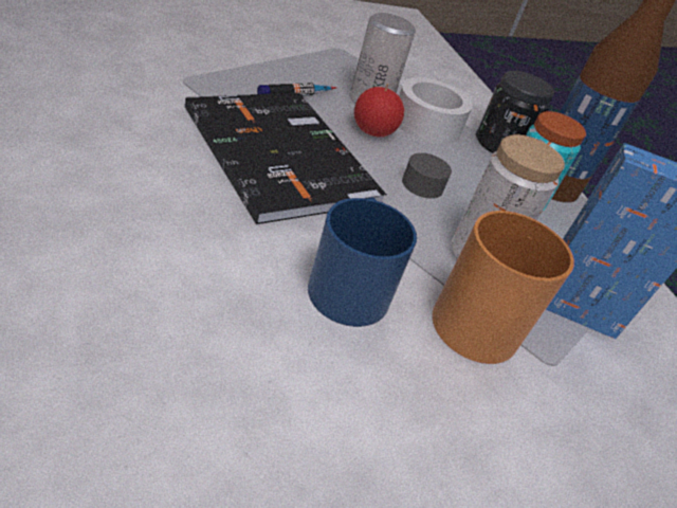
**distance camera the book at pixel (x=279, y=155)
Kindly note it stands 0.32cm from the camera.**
It looks closer to 67cm, so I'd double-check that 0.32cm.

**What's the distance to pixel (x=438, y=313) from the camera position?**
about 53cm

